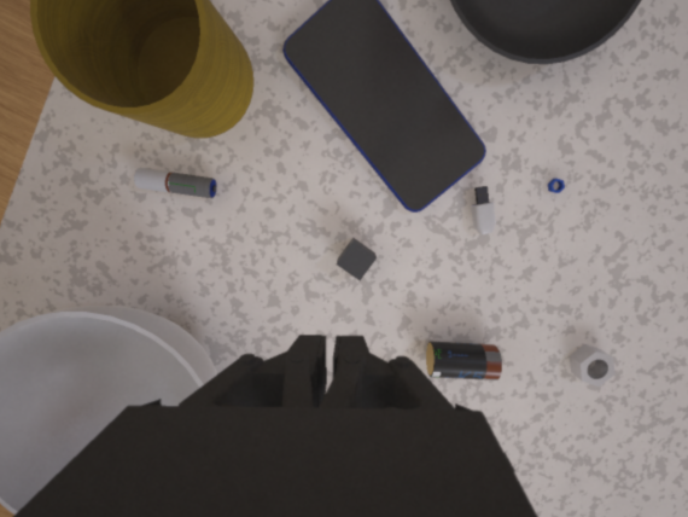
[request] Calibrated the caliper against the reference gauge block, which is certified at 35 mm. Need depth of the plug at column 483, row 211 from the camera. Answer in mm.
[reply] Roughly 237 mm.
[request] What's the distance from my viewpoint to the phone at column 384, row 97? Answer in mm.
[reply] About 226 mm.
